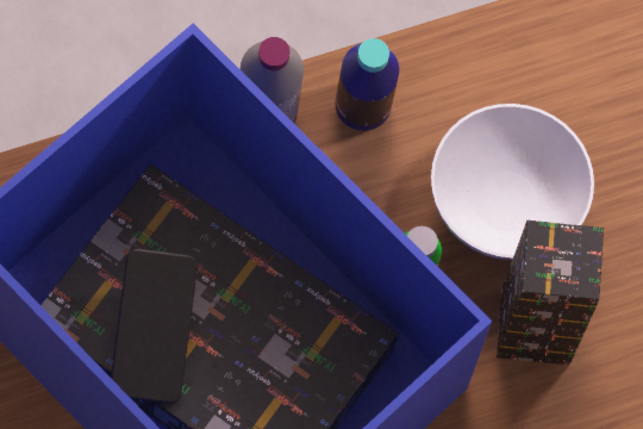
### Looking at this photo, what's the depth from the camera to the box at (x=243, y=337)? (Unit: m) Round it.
3.3

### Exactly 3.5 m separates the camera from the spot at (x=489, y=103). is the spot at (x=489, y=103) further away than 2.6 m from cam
Yes.

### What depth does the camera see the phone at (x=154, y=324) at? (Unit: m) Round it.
3.3

